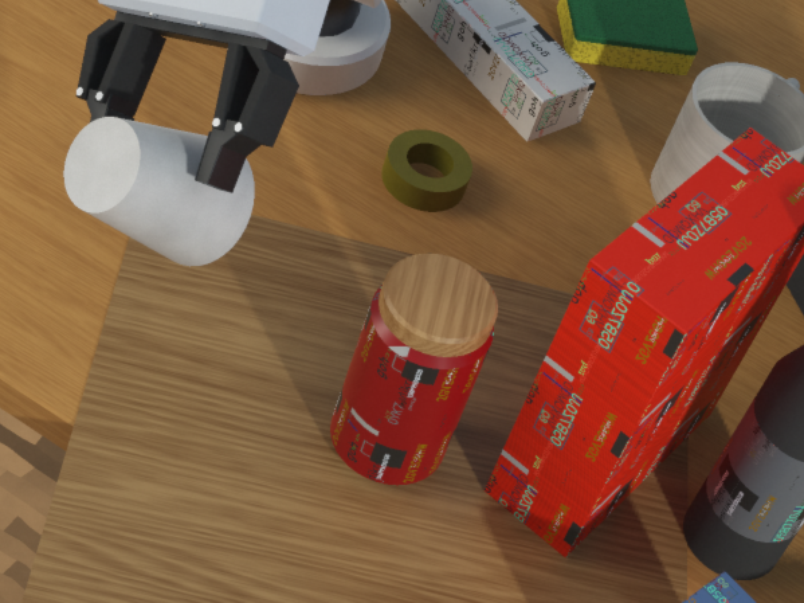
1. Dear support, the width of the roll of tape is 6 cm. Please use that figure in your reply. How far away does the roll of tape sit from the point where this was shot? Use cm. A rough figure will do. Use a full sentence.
The camera sees the roll of tape at a depth of 132 cm.
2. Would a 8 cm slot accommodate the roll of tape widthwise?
yes
